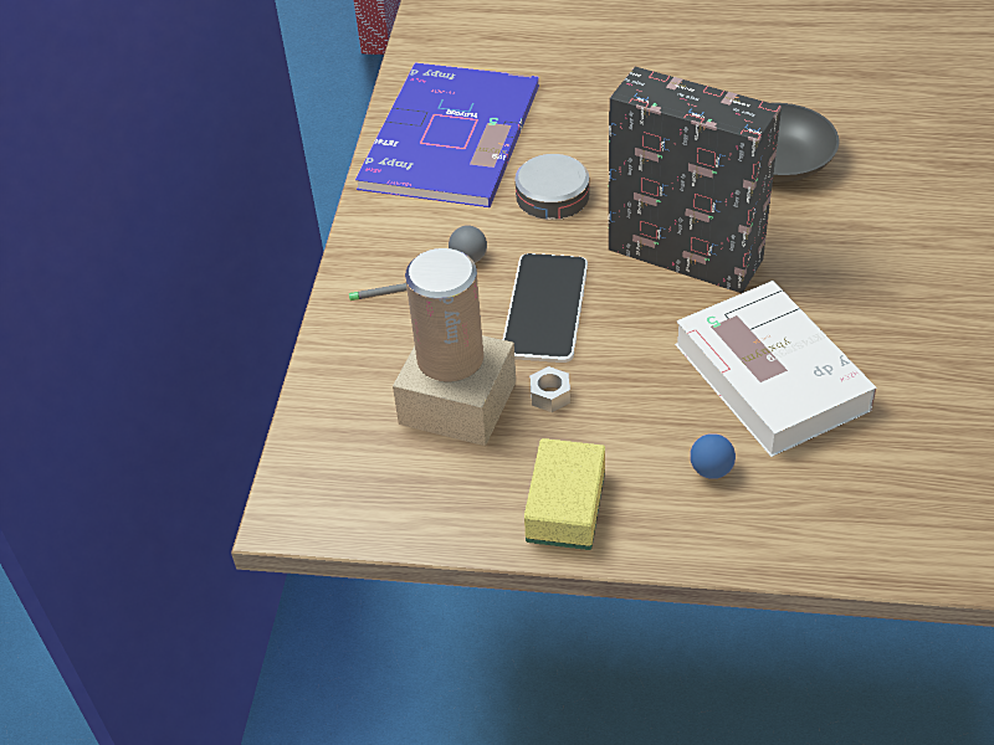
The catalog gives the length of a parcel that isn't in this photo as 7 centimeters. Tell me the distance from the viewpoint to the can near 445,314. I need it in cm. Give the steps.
Real span ≈ 13.2 cm
Edges: (438, 248), (450, 382)
Apparent span = √((450 − 438)² + (382 − 248)²) = 135 px
Focal length ≈ 1390 px
Depth = focal length × real span / apparent span = 1390 × 13.2 / 135 = 135.9 cm
